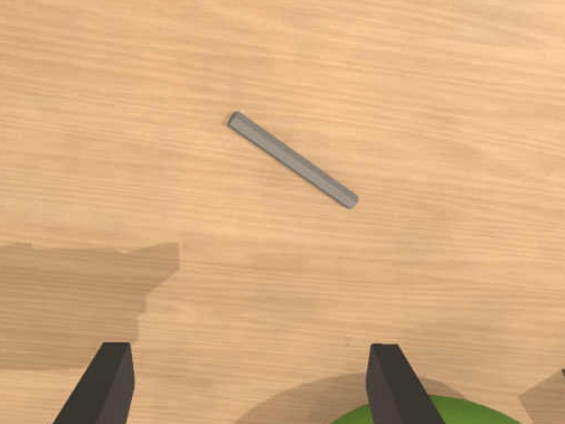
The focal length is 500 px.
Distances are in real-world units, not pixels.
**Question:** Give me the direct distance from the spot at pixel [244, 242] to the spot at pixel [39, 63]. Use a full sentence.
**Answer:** Measured in 3D, the distance from the spot at pixel [244, 242] to the spot at pixel [39, 63] is 10 centimeters.

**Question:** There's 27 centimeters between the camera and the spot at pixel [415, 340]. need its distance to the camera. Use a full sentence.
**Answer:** The camera is separated from the spot at pixel [415, 340] by 27 centimeters.

